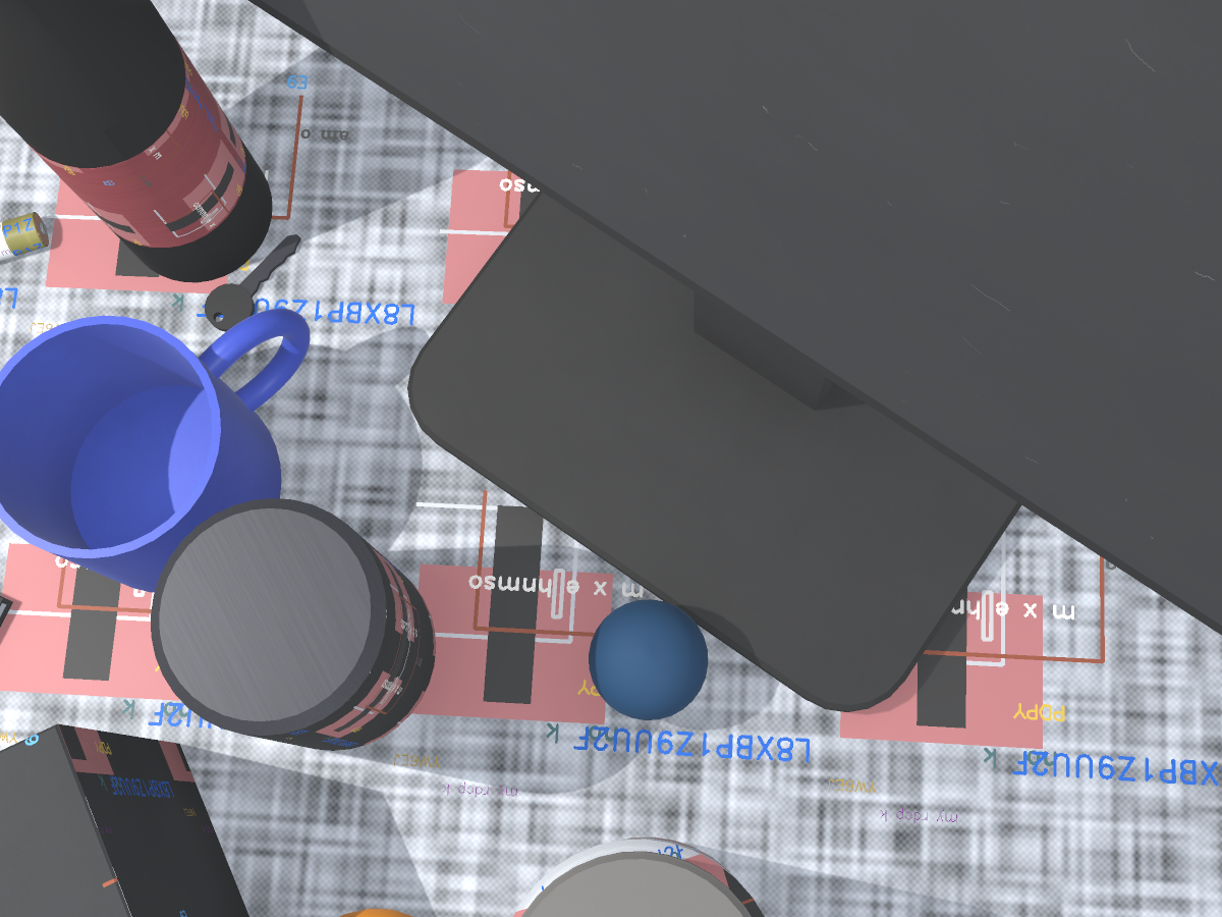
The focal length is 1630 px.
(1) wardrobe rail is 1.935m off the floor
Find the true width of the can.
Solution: 0.073m
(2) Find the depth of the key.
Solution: 0.638m
